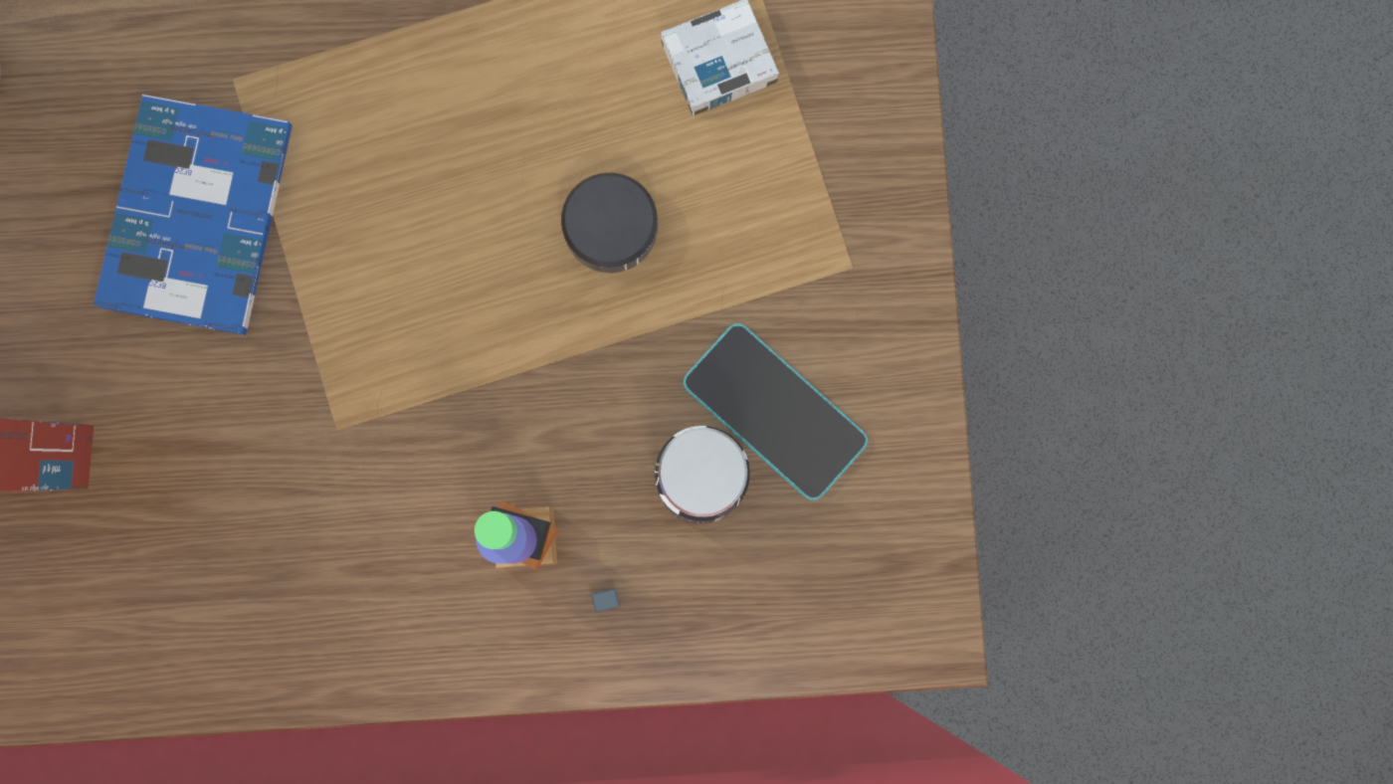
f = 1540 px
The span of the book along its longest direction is 0.2 m.
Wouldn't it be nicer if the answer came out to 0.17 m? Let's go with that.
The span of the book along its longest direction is 0.2 m.
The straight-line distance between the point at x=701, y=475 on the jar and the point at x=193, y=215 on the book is 0.52 m.
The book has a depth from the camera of 1.37 m.
